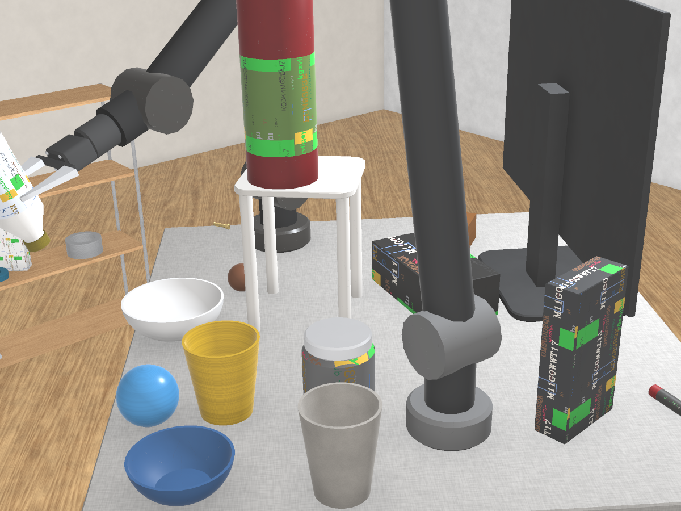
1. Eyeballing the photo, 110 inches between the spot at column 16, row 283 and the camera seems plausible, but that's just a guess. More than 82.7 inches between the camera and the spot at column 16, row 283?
Yes.
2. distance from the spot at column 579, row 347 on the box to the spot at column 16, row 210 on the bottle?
Roughly 26.2 inches.
